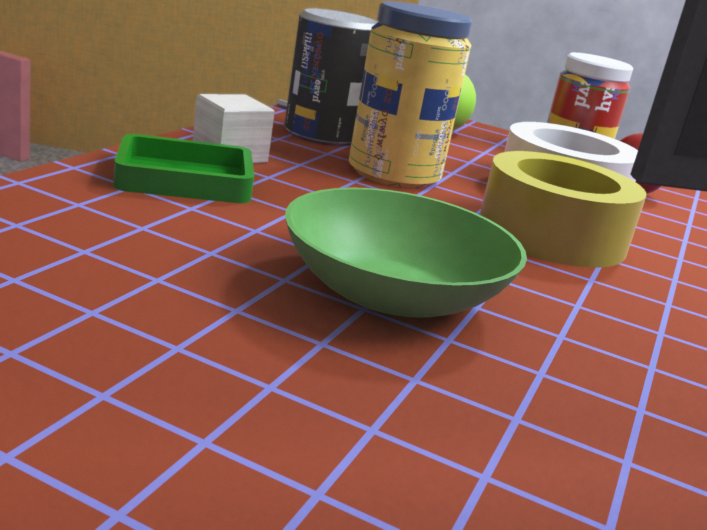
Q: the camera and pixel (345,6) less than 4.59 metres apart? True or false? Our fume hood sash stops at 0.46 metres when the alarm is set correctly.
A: true
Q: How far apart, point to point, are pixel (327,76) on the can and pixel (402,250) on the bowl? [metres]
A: About 0.26 metres.
